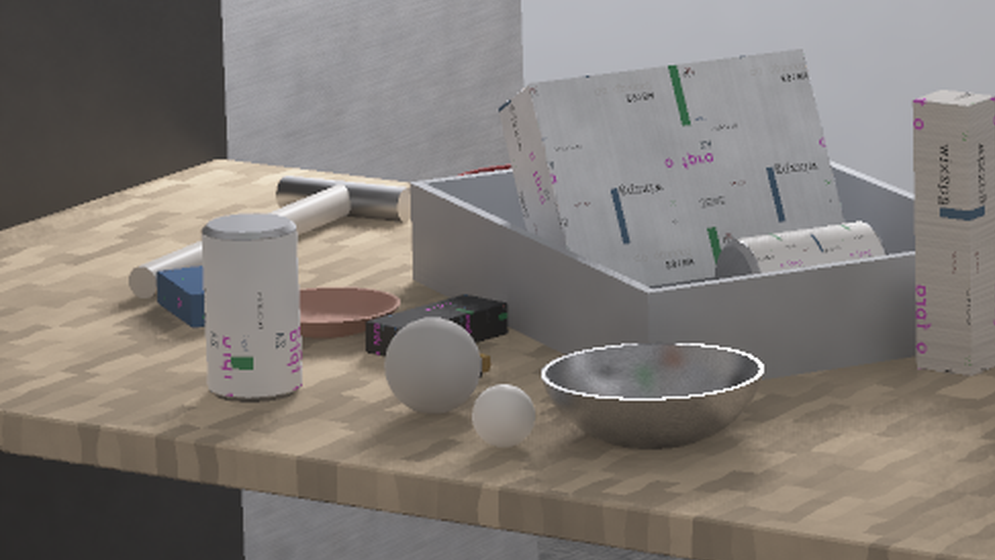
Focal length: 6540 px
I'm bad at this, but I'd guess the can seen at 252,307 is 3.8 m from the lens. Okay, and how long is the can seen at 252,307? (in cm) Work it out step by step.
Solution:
Distance ≈ 455.9 cm
Edges: (248, 213), (255, 401)
Apparent size = √((255 − 248)² + (401 − 213)²) = 188 px
Real size = distance × apparent size / focal length = 455.9 × 188 / 6540 = 13.1 cm
